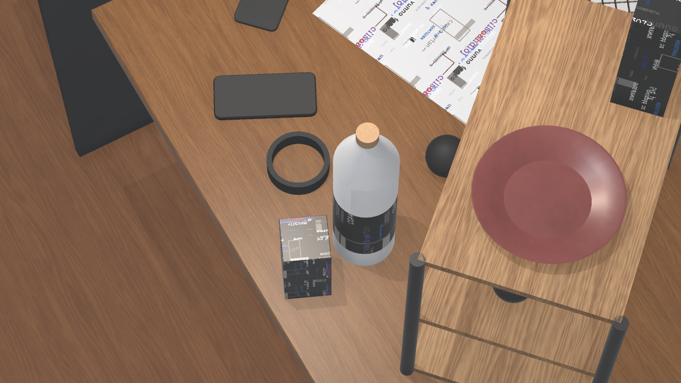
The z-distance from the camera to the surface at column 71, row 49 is 3.41m.
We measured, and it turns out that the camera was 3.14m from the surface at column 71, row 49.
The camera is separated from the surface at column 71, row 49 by 3.14m.
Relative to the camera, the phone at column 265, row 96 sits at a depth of 2.55m.
